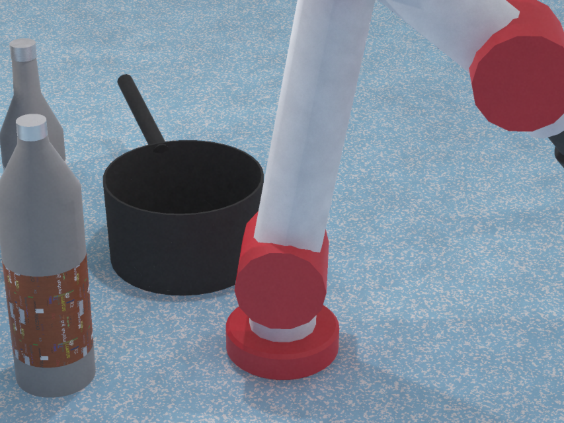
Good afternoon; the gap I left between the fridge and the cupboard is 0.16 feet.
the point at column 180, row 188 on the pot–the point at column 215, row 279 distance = 0.6 feet
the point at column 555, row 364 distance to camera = 4.7 feet
